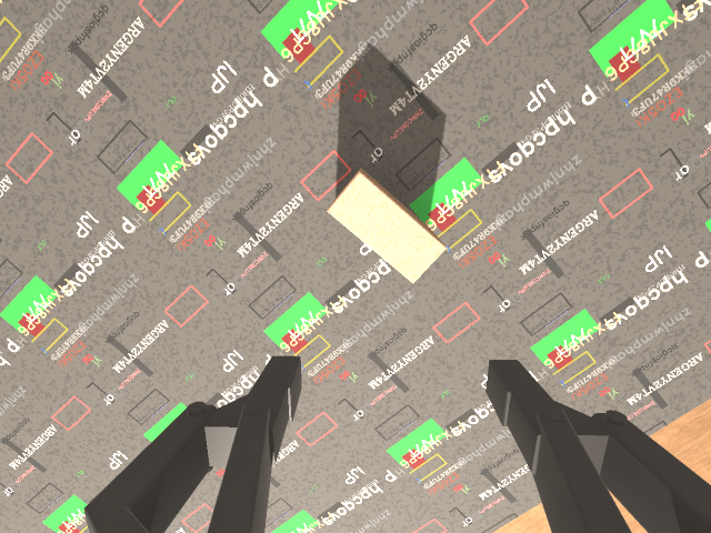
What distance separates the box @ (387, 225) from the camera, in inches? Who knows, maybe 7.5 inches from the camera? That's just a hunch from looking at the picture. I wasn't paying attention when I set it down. 9 inches
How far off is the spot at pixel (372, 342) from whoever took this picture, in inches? 12.9 inches
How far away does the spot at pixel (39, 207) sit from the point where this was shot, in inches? 11.9 inches
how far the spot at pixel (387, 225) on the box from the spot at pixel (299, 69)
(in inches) 5.3 inches
